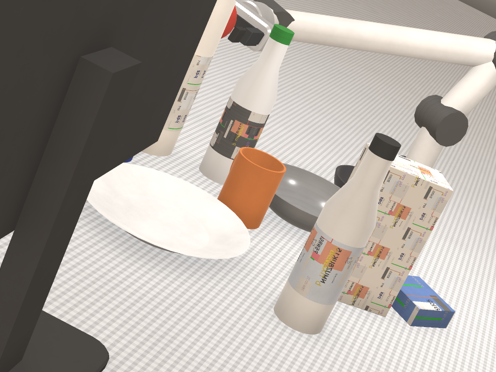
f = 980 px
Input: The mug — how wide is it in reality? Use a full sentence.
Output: In reality, the mug is 0.064 metres wide.
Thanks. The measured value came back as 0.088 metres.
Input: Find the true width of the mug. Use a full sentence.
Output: The physical width of the mug comes out to 0.088 metres.
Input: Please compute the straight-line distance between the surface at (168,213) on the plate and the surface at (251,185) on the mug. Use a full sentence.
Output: Between the surface at (168,213) on the plate and the surface at (251,185) on the mug, the distance is 0.158 metres.
